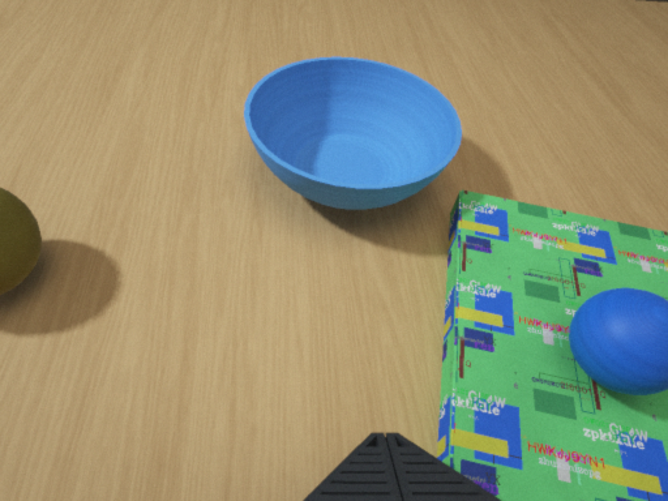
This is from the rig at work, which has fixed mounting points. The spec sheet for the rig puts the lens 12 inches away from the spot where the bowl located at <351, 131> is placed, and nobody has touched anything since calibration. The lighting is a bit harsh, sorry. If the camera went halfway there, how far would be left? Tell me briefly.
That comes to 6 inches.
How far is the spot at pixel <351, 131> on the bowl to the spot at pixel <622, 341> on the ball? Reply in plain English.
Straight-line distance, the spot at pixel <351, 131> on the bowl to the spot at pixel <622, 341> on the ball: 8.1 inches.
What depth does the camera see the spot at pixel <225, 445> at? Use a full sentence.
The distance between the lens and the spot at pixel <225, 445> is 7 inches.
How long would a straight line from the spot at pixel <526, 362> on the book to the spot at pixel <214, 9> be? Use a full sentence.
Going straight from the spot at pixel <526, 362> on the book to the spot at pixel <214, 9> covers 15.9 inches.
